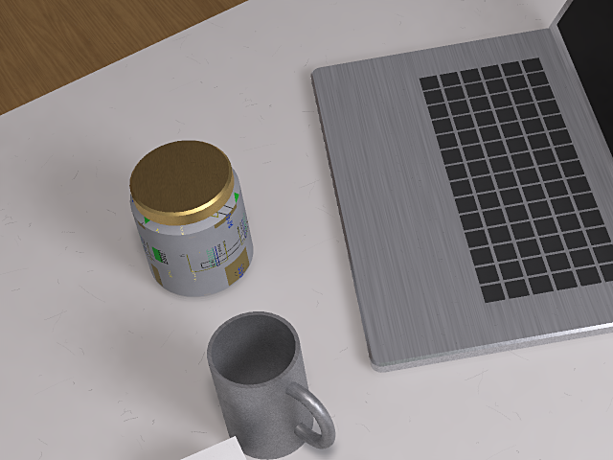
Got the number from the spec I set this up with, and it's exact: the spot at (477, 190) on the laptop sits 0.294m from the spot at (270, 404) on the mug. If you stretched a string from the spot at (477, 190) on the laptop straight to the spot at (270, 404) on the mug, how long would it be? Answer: 0.294m, as you mentioned.
